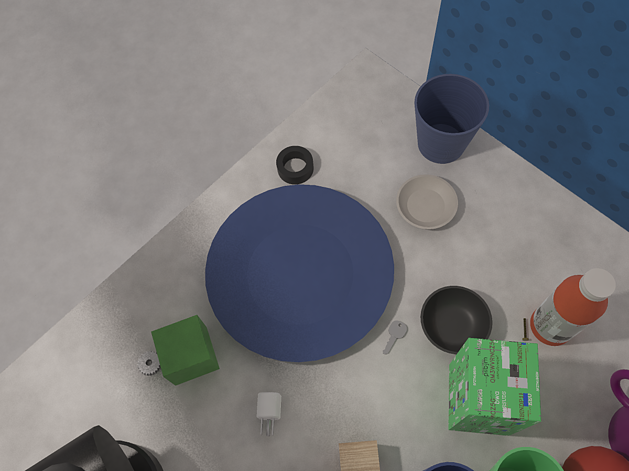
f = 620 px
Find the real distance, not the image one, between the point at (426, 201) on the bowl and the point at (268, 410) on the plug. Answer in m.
0.332

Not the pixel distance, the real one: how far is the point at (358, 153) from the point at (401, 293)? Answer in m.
0.208

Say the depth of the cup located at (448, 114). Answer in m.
0.841

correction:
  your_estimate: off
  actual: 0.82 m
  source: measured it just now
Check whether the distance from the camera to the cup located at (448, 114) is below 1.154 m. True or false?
true

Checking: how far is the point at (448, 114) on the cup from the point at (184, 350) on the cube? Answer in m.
0.45

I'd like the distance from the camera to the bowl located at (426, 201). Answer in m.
0.791

